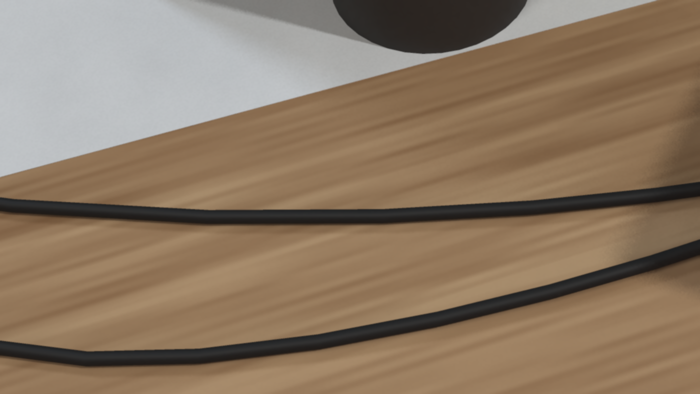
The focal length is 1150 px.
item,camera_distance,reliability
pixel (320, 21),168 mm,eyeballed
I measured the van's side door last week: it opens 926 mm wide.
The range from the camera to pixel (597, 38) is 323 mm.
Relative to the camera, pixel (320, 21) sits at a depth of 337 mm.
